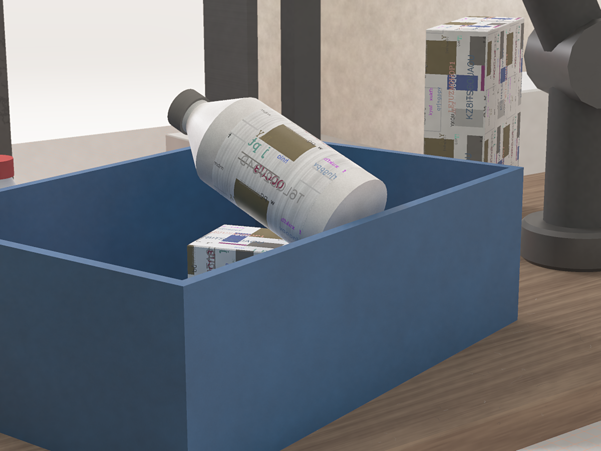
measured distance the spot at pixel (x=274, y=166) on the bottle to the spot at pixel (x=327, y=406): 6.2 inches
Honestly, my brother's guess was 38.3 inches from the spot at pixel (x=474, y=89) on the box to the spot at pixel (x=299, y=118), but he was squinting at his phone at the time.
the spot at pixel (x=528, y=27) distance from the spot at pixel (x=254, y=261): 165.3 inches
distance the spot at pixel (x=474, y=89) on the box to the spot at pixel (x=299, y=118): 68.7 inches
